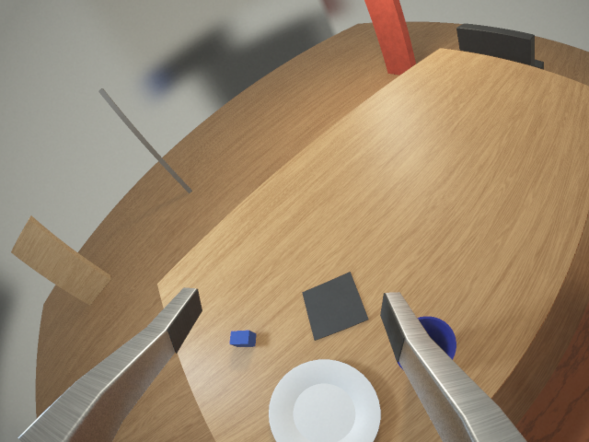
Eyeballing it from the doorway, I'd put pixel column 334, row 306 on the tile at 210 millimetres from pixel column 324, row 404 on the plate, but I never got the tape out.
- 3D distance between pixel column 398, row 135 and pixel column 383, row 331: 502 millimetres
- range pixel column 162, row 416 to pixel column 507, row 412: 1888 millimetres
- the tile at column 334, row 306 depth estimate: 450 millimetres
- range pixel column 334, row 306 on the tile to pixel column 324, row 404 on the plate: 175 millimetres
